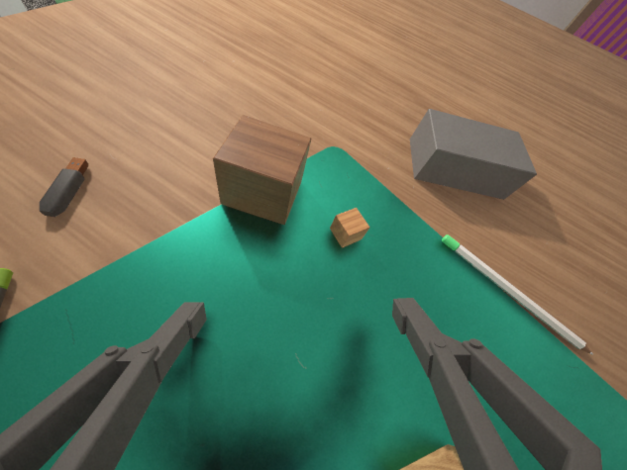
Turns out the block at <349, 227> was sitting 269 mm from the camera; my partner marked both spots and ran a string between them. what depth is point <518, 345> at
roughly 270 mm

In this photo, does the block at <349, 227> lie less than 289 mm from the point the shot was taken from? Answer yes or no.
yes

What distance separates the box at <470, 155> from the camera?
roughly 323 mm

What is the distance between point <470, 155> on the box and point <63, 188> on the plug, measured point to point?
roughly 425 mm

